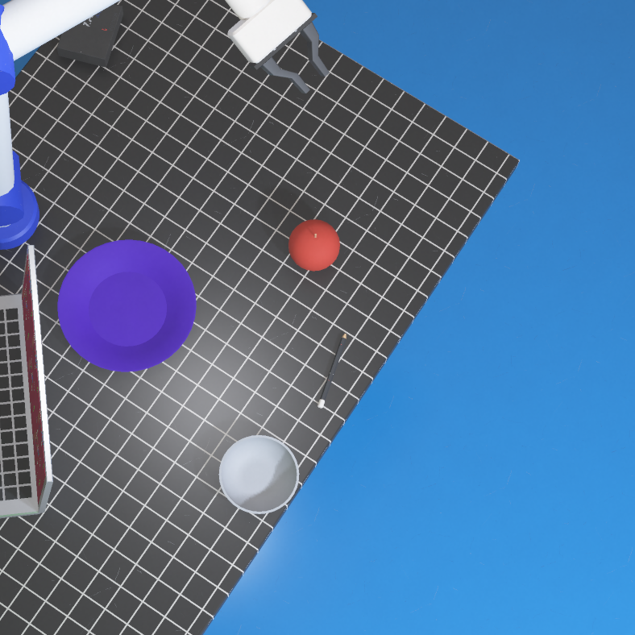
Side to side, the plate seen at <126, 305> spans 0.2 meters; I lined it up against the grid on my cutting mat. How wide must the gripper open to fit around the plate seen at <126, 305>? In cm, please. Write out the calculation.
Physical size = 20.0 cm, as given
So the width is 20.0 cm.
